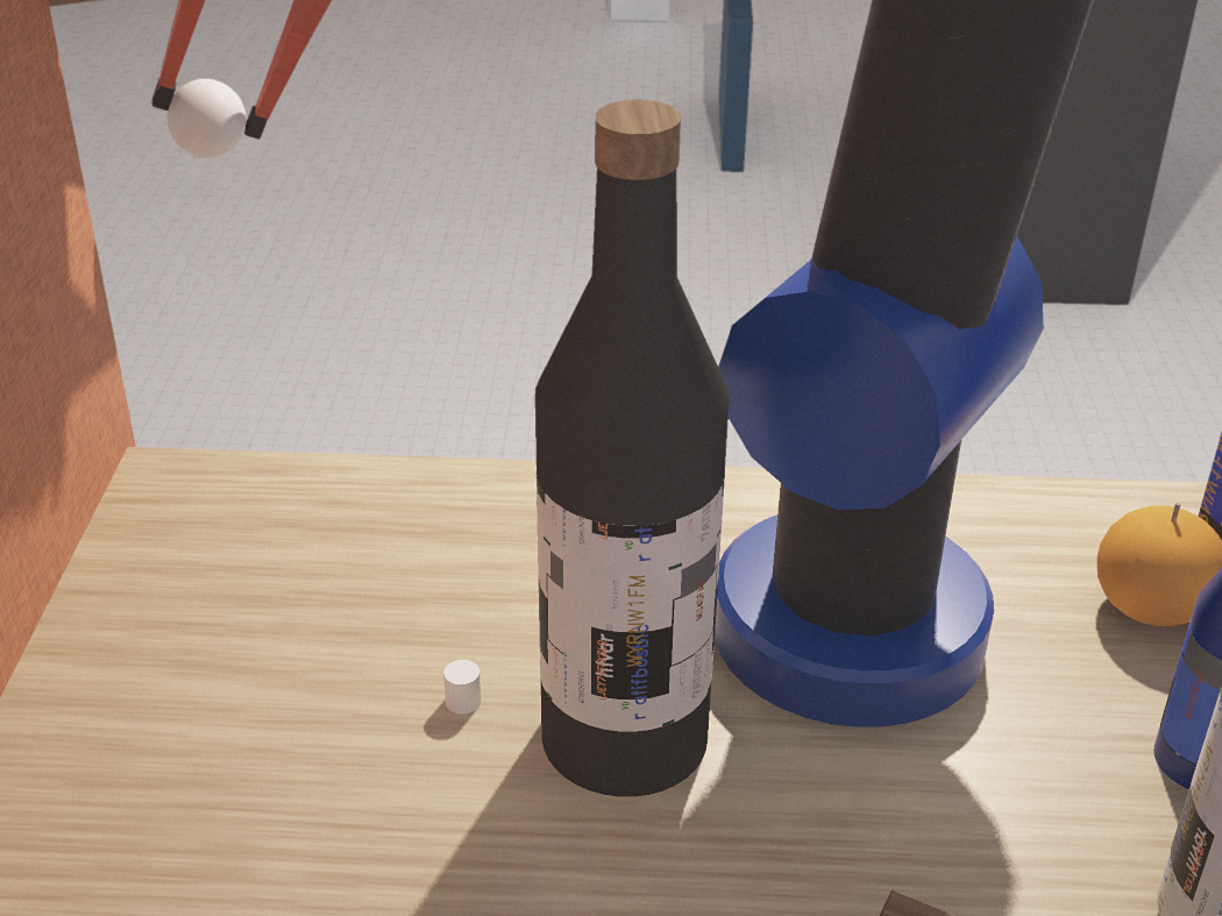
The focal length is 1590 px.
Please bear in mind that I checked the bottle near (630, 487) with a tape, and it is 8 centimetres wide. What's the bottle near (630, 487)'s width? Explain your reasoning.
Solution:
True size = 8.0 cm, as given
There's nothing to calculate: the width is 8.0 cm.
